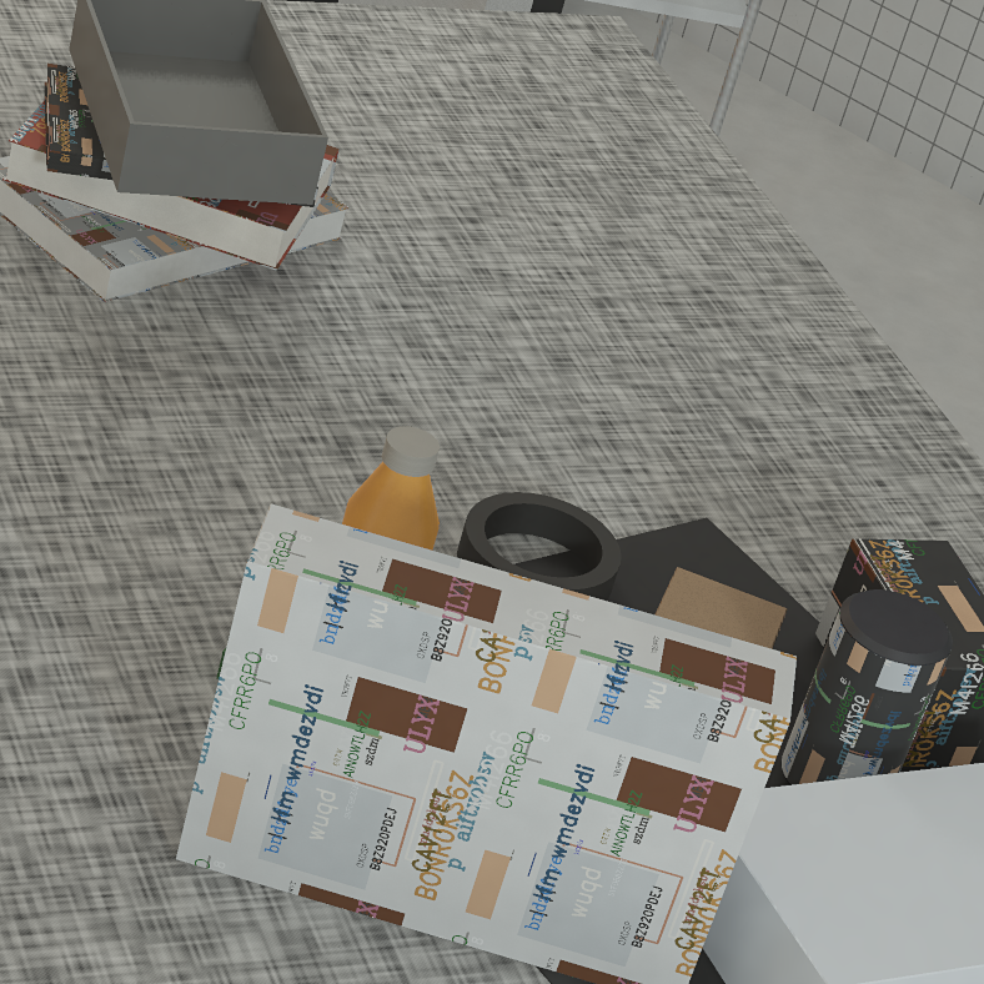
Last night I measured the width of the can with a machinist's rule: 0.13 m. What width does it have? 0.13 m
